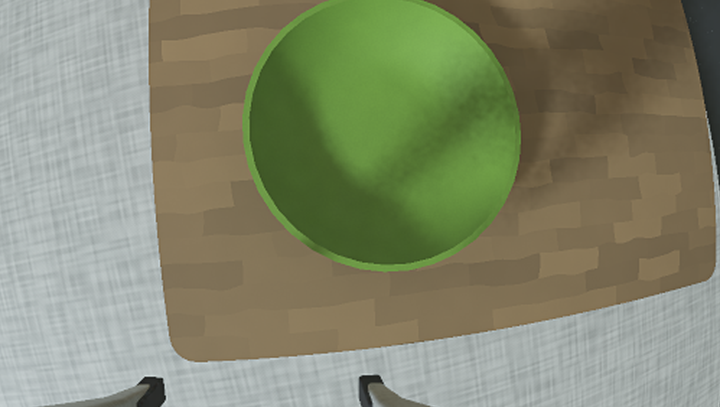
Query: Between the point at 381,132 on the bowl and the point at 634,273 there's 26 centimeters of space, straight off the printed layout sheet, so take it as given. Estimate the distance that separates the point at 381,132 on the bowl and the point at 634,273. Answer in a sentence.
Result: In the real scene, the point at 381,132 on the bowl and the point at 634,273 are separated by 26 centimeters, point to point.
